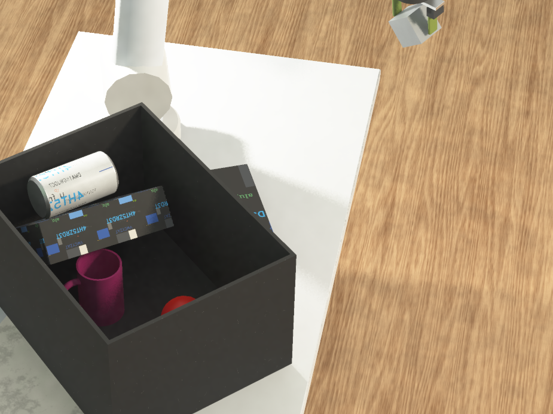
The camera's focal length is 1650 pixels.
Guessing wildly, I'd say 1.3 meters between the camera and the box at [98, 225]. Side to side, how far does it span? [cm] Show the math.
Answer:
Distance from the camera ≈ 238.5 cm
Opposite edges: (88, 206), (101, 248)
Span in pixels = √((101 − 88)² + (248 − 206)²) = 44 px
Real span = distance from the camera × span in pixels ÷ focal length = 238.5 × 44 ÷ 1650 = 6.4 cm
